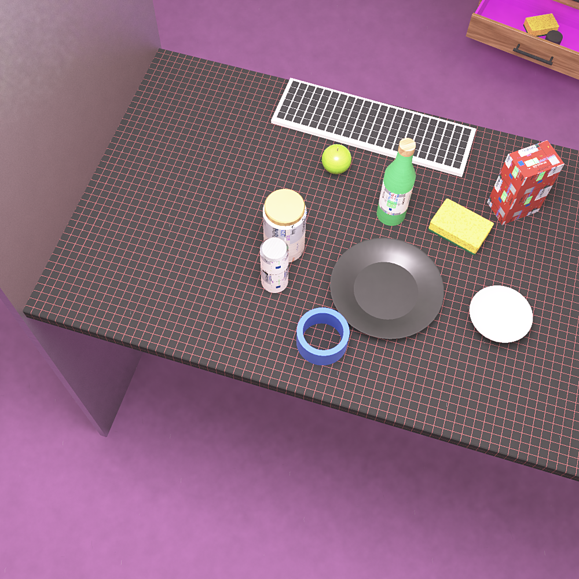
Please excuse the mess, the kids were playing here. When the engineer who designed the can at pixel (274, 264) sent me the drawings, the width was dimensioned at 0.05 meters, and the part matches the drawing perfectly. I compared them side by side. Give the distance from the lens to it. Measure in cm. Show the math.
Physical size = 5.0 cm, as given
Edge pixels: (260, 264), (288, 264)
Size in pixels = 288 − 260 = 28 px
Focal length ≈ 760 px
Distance = focal length × physical size ÷ size in pixels = 760 × 5.0 ÷ 28 = 135.7 cm
